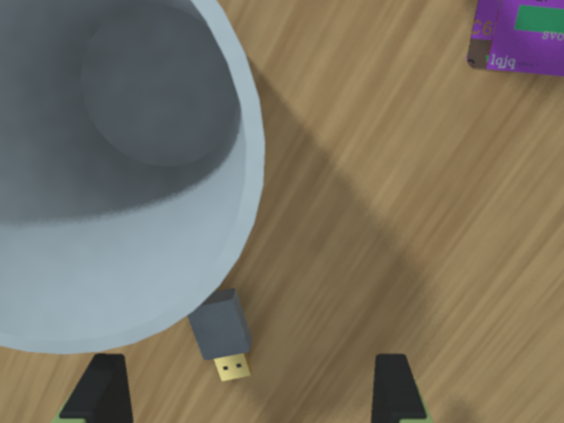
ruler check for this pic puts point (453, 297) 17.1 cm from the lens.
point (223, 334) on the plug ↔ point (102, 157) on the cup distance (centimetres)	6.8
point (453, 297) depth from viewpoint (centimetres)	17.1
